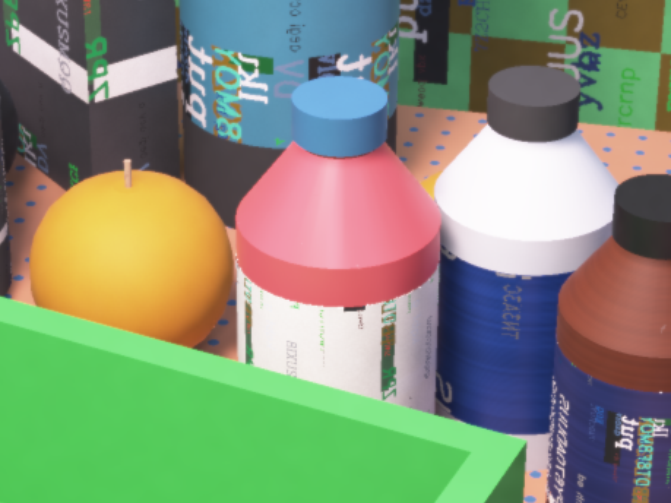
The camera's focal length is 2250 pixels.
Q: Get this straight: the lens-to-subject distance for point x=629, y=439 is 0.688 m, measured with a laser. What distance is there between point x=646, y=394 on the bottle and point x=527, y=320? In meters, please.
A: 0.07
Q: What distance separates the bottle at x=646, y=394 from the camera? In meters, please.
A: 0.678
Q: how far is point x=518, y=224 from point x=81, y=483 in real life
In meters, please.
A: 0.163
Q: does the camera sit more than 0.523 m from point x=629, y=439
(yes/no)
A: yes
